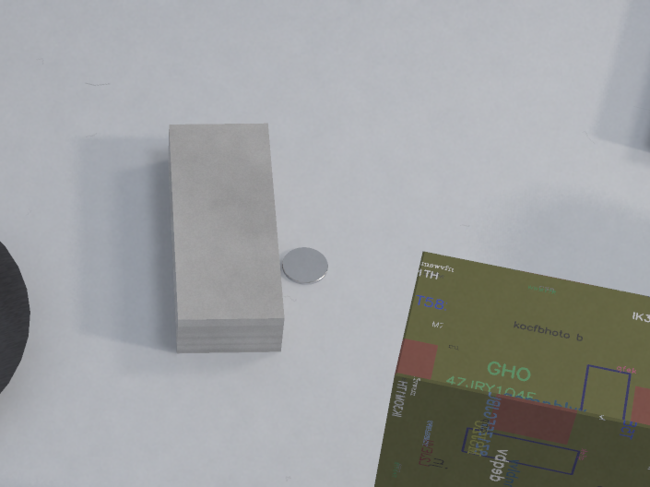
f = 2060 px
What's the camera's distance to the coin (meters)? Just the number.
1.025
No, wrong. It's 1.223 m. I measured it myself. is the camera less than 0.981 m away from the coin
No
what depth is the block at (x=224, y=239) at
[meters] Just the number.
1.196
